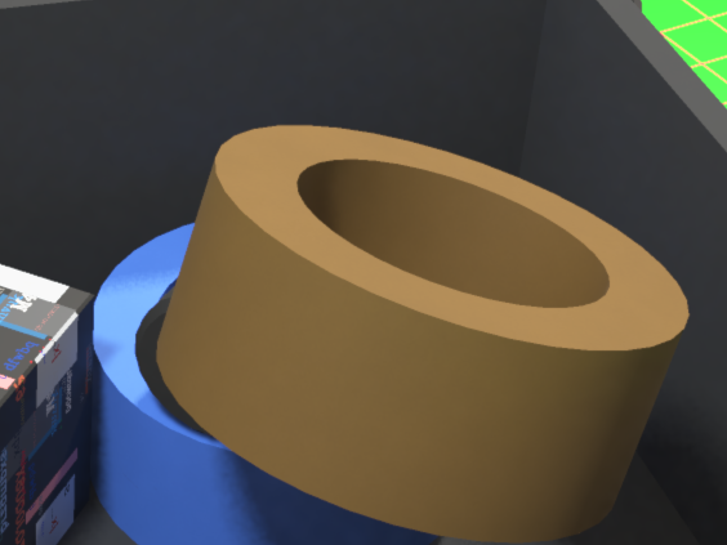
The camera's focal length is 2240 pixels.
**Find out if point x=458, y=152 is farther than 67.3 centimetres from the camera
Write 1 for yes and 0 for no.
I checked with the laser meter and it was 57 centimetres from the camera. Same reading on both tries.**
0.

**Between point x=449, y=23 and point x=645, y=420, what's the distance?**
About 16.3 centimetres.

